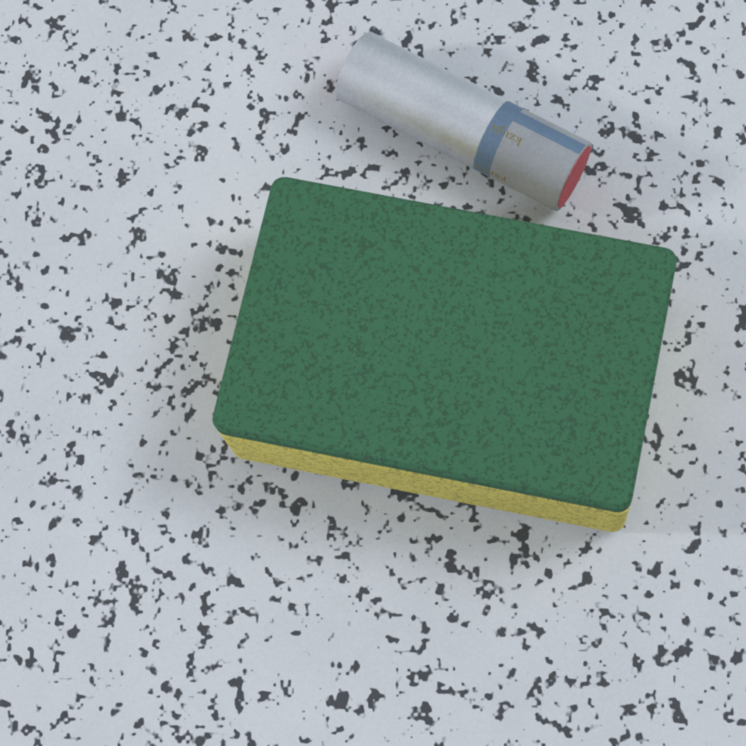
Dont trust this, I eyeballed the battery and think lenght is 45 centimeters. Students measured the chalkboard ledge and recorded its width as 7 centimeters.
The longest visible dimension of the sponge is 11 centimeters.
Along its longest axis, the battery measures 7 centimeters.
